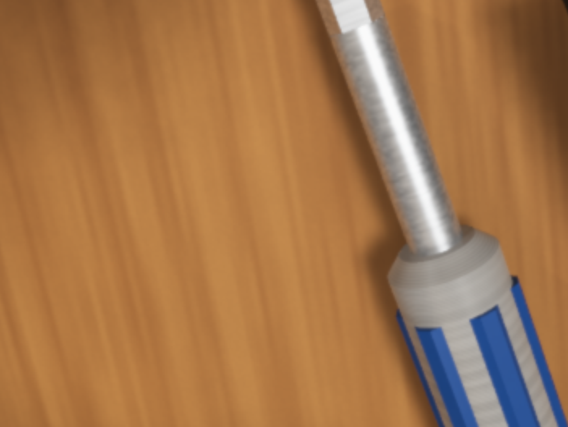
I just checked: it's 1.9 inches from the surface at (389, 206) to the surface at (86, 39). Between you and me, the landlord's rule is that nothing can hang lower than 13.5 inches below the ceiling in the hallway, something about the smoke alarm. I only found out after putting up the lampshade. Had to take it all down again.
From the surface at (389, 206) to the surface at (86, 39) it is 1.9 inches.
